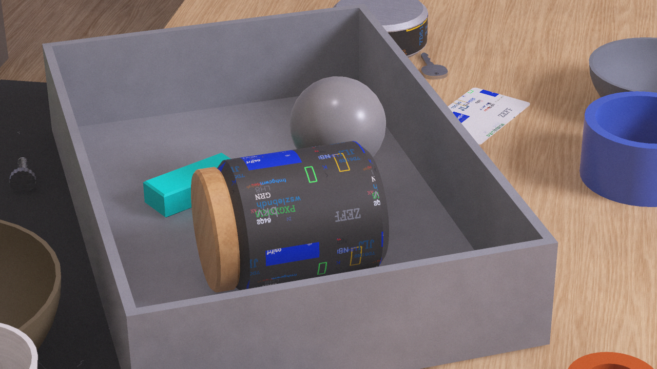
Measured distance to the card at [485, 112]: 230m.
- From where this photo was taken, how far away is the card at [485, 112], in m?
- I think there's been a mix-up: it looks like 1.195m, not 230m.
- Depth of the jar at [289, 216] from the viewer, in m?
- 0.918m
